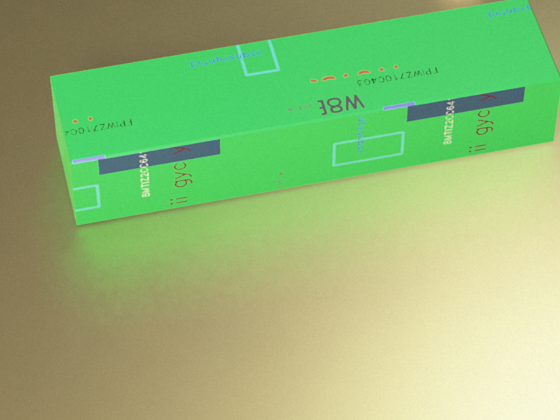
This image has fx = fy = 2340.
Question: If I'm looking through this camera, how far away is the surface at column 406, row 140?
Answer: Its depth is about 93.6 cm.

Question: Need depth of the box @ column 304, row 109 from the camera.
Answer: 91.8 cm or so.

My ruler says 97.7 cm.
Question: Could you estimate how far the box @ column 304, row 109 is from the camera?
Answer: 97.7 cm.

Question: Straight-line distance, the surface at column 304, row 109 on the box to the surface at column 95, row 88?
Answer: I get 8.9 cm.

